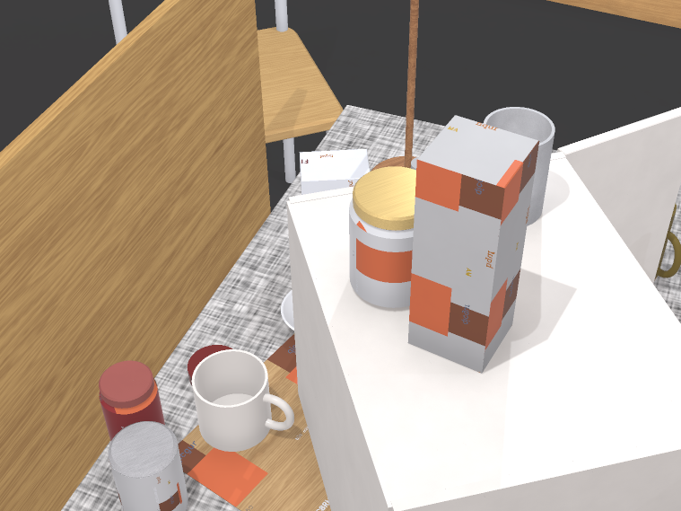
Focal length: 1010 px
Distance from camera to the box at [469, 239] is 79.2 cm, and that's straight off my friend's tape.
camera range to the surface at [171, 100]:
150.9 cm
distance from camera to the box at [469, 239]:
79.2 cm
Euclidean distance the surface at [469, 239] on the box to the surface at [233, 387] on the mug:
55 cm
